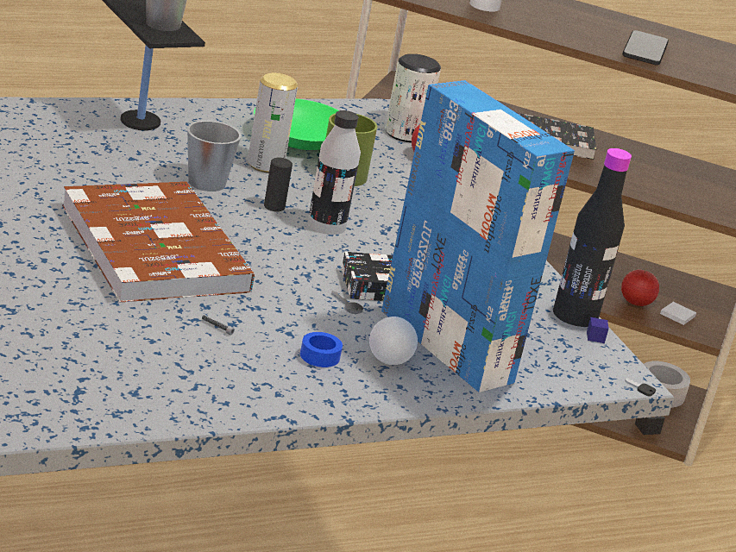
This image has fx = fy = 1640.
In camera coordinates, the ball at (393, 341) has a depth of 6.2 ft.
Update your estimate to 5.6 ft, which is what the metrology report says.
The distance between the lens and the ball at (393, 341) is 5.6 ft.
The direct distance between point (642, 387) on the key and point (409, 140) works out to 2 ft.
